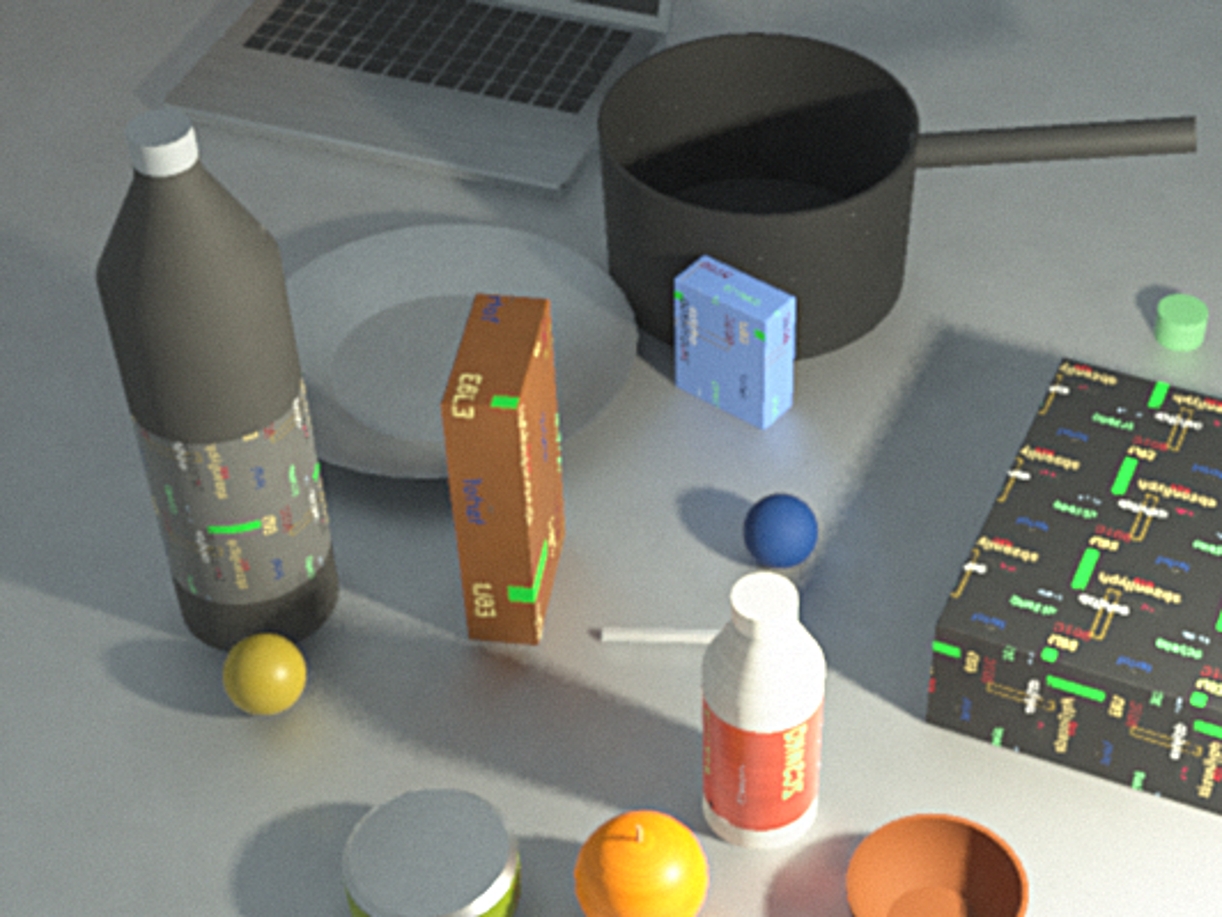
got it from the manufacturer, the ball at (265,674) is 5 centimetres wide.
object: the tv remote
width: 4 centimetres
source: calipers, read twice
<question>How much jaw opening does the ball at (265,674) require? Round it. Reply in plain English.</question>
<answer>5 centimetres wide.</answer>
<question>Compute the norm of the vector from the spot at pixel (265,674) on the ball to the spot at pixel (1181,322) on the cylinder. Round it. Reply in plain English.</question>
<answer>74 centimetres</answer>
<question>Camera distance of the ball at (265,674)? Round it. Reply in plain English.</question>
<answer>The depth is 137 centimetres.</answer>
